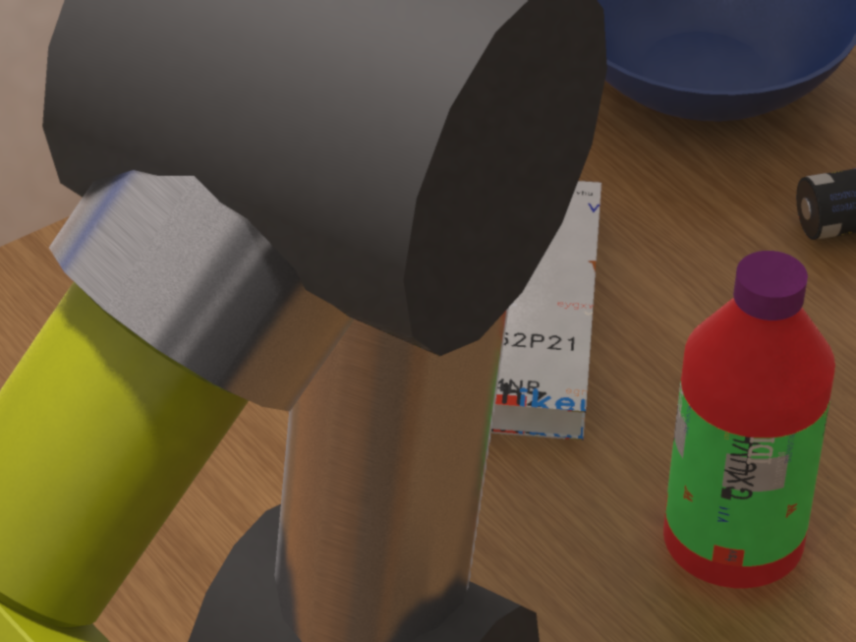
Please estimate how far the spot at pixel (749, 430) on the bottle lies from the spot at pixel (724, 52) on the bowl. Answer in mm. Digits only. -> 411
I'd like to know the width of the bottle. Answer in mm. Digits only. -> 64
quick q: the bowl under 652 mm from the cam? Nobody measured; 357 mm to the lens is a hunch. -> no
